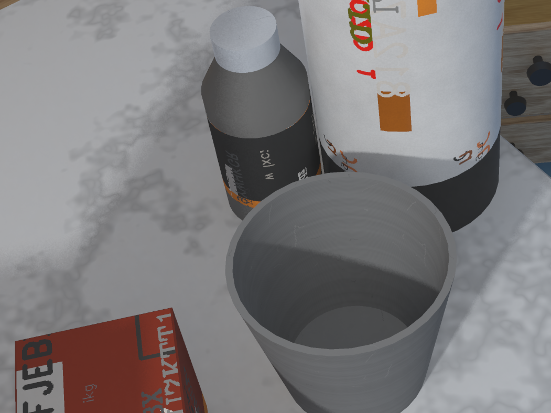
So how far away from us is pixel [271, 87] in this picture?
49.1 centimetres
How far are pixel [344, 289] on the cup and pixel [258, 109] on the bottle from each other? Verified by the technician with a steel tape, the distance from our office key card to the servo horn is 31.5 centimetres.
9.1 centimetres
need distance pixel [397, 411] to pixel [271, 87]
15.2 centimetres
